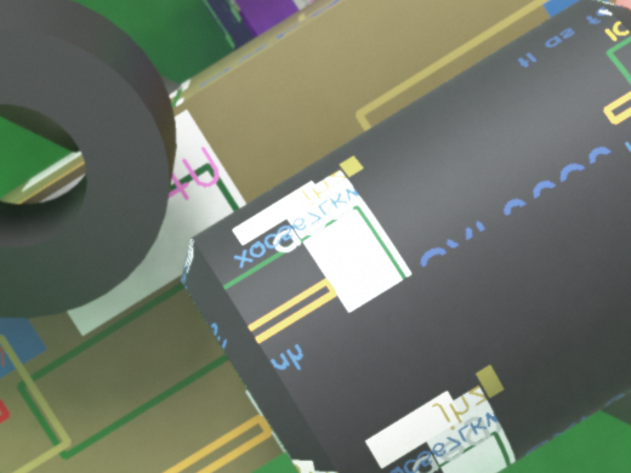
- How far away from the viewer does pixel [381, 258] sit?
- 558 mm
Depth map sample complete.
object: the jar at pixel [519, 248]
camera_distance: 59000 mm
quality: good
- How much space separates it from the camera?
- Roughly 557 mm. The 59000 mm figure must have the wrong number or unit.
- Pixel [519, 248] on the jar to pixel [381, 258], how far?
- 25 mm
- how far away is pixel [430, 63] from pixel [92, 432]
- 105 mm
